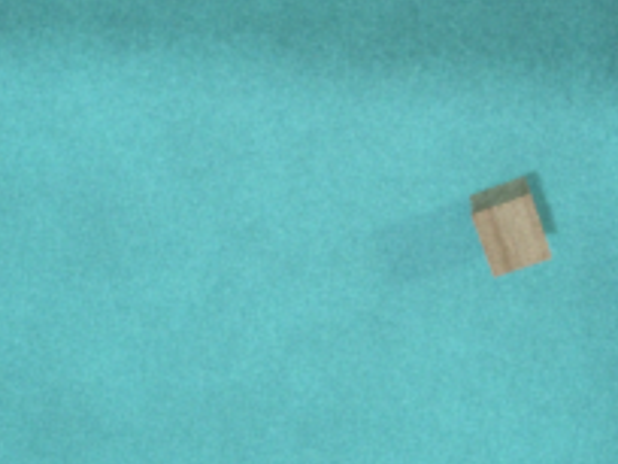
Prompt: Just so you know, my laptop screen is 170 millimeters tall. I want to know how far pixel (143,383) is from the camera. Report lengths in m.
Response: 0.456

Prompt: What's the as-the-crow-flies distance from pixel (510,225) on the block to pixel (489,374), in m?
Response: 0.078

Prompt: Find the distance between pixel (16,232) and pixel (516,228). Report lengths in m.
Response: 0.201

